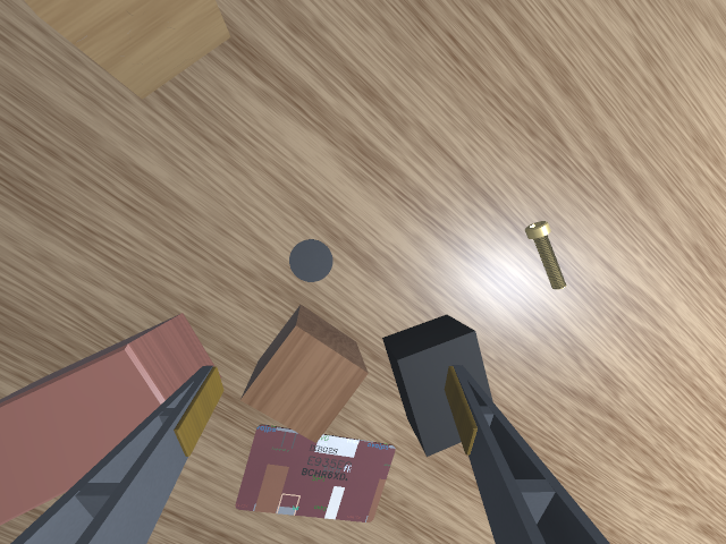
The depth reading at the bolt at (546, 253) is 17 cm.
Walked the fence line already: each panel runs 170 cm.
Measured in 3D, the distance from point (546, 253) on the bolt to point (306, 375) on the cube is 15.3 cm.
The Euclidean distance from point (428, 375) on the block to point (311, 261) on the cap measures 8.2 cm.
